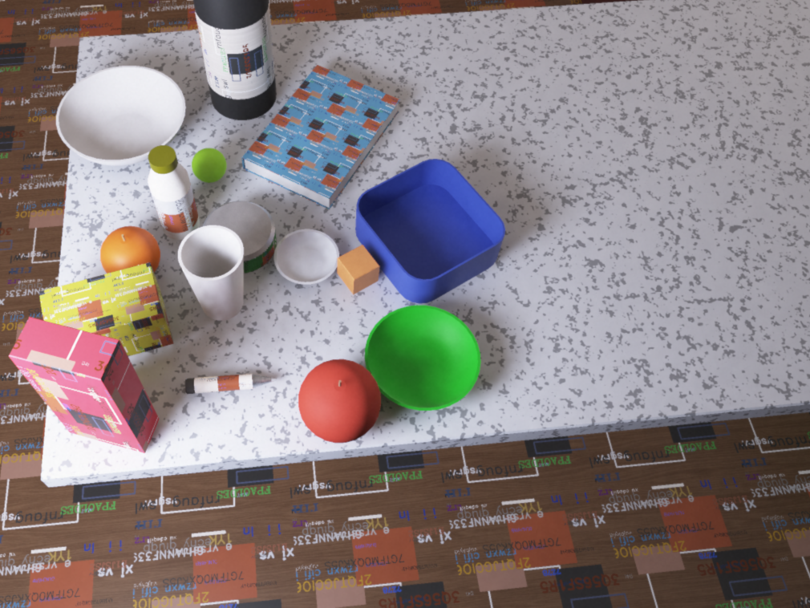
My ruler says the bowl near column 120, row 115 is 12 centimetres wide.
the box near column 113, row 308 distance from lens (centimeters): 63.8
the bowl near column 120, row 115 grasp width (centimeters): 12
